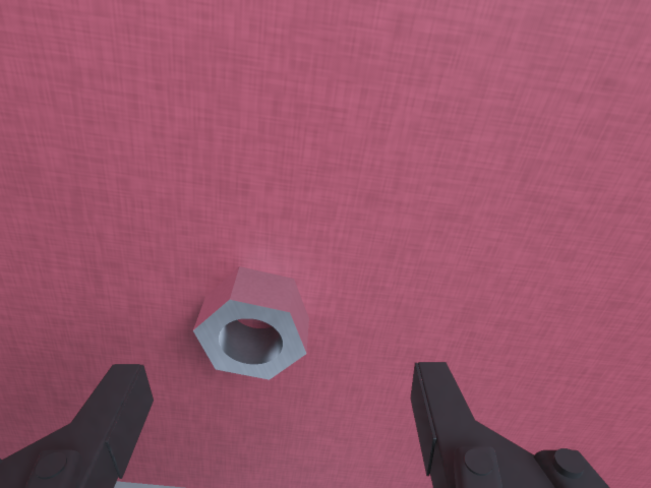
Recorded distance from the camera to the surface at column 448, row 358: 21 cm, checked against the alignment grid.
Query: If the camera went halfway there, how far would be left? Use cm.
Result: 10.5 cm
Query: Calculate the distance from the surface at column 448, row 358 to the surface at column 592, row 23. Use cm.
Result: 14.2 cm
